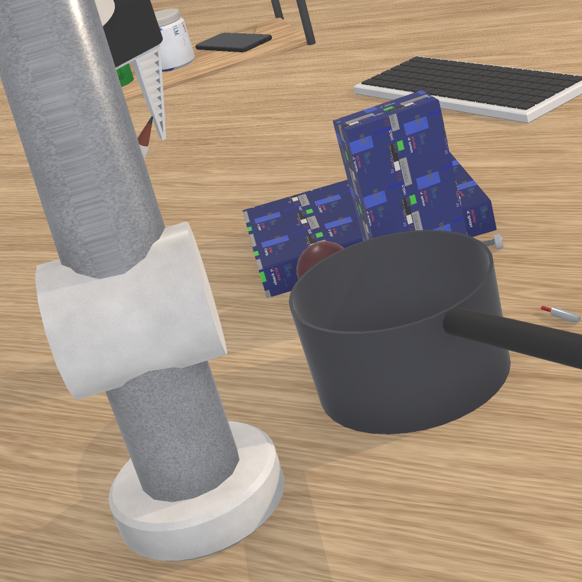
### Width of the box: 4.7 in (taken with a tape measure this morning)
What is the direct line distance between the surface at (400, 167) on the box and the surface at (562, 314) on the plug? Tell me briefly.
9.5 in

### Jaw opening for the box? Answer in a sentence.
It's 4.7 in, as stated.

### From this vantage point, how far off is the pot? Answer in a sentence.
The camera is 43 in from the pot.

